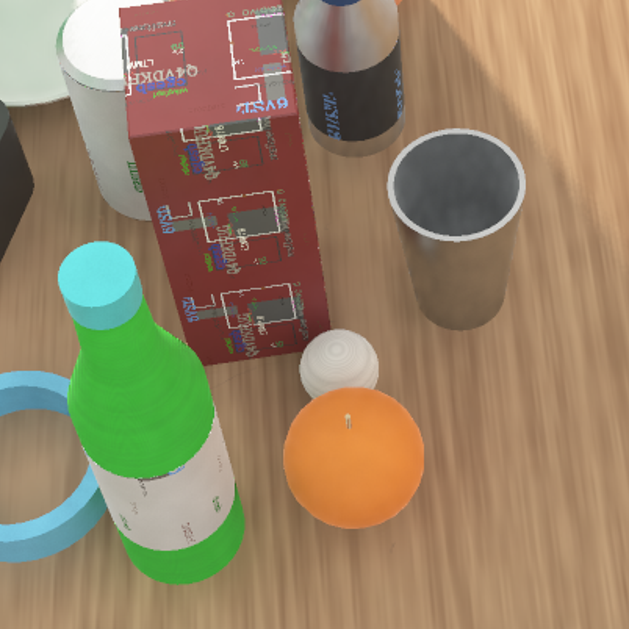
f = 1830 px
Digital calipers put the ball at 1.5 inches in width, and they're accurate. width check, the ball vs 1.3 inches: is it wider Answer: Yes
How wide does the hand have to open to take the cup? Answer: 2.3 inches
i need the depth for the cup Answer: 37.1 inches
